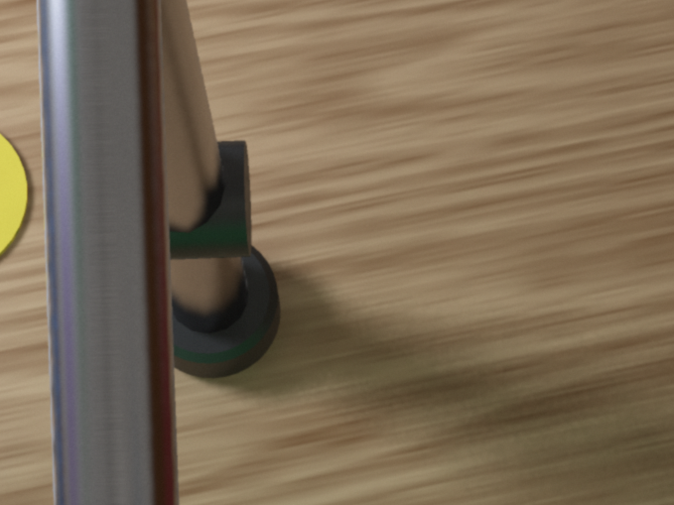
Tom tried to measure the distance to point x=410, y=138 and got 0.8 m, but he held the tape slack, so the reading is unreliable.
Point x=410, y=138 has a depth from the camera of 1.5 m.
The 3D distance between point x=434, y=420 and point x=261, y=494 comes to 0.1 m.
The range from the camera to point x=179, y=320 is 1.4 m.
